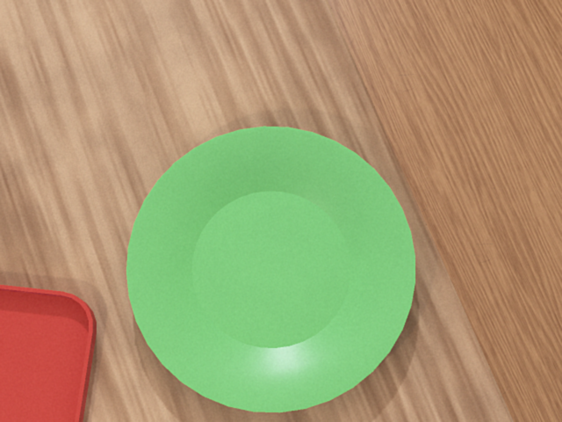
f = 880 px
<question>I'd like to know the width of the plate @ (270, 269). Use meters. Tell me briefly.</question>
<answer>Looks like 0.162 metres.</answer>
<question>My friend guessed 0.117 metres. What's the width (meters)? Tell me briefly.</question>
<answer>0.162 metres wide.</answer>
